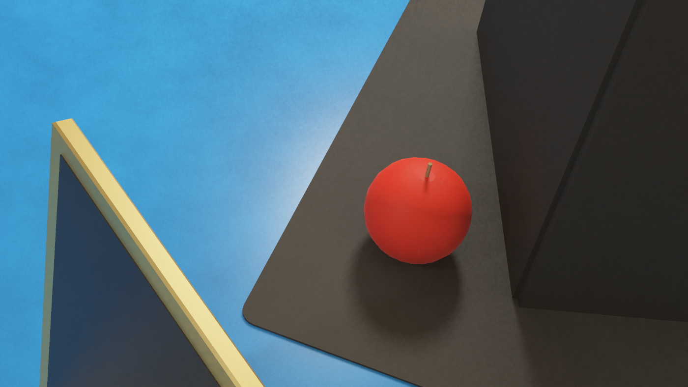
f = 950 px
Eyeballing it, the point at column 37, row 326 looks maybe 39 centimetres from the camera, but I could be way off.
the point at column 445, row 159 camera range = 66.8 centimetres
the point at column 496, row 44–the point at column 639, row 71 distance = 25.8 centimetres
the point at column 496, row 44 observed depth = 70.1 centimetres
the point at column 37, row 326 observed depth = 53.5 centimetres
